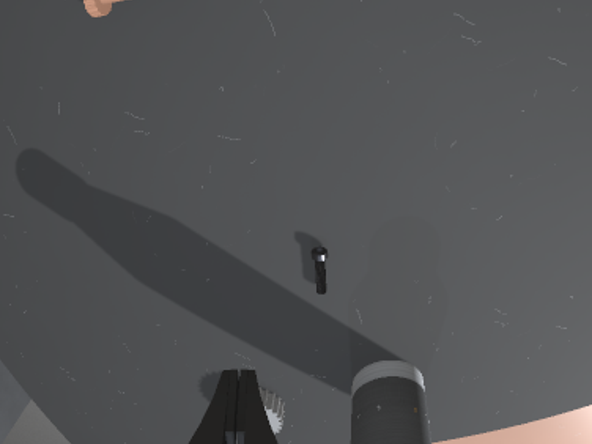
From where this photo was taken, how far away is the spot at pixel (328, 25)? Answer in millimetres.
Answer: Roughly 185 mm
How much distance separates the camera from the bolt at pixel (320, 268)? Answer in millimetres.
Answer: Roughly 238 mm
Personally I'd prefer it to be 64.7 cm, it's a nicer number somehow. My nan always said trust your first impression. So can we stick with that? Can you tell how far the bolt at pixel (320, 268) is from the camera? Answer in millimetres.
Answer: Roughly 238 mm
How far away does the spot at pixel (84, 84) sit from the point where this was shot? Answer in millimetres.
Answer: Roughly 207 mm
